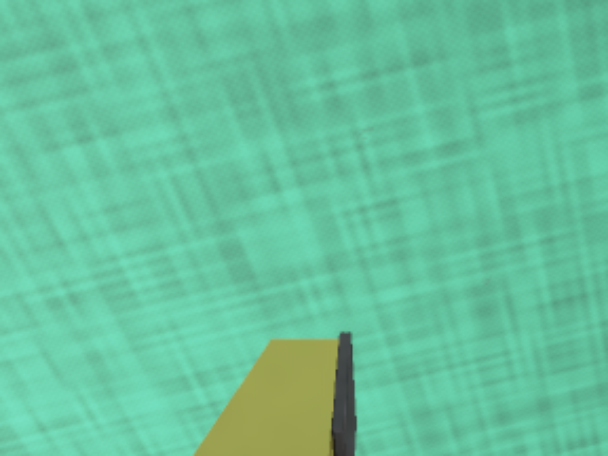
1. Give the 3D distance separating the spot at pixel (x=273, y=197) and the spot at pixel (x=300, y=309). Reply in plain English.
Somewhere around 3.5 centimetres.
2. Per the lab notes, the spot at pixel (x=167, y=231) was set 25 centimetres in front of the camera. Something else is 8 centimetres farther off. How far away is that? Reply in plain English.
Going by the figure you gave, it's 33 centimetres.
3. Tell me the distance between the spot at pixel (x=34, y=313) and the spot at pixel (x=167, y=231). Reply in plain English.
4.1 centimetres
